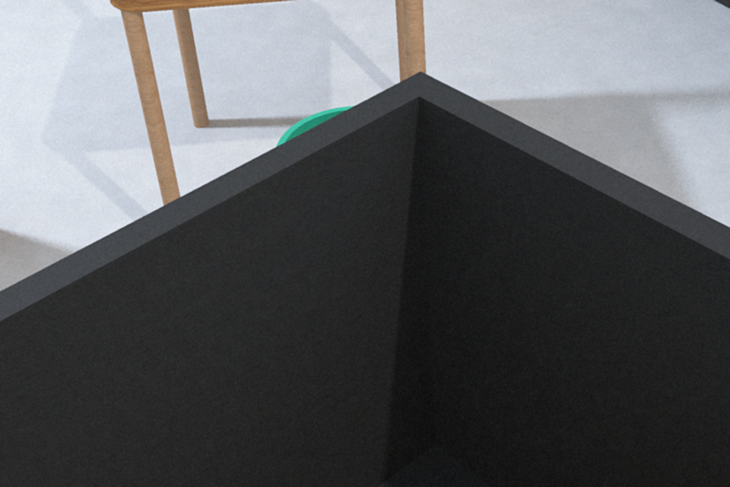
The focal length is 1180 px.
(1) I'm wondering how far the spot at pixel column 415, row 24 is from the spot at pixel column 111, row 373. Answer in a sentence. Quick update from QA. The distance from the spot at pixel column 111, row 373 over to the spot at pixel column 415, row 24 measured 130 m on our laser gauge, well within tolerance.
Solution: It looks closer to 131.5 centimetres, so I'd double-check that 130 m.
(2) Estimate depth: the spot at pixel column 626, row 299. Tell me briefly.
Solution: Looks like 34.9 centimetres.
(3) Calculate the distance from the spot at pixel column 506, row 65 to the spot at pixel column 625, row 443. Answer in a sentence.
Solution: That's roughly 191.4 centimetres.
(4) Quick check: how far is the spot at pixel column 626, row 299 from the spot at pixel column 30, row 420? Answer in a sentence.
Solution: It's about 17.6 centimetres.
